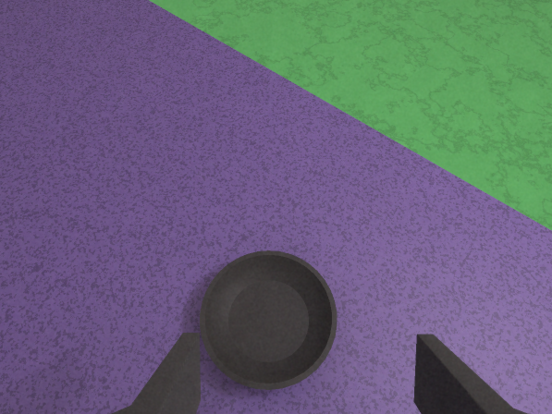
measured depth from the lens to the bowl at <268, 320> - 21.4 centimetres
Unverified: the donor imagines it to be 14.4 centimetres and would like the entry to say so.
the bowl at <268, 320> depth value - 21.4 centimetres
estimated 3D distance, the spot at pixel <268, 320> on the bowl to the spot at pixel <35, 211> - 18.8 centimetres
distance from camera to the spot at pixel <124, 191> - 26.7 centimetres
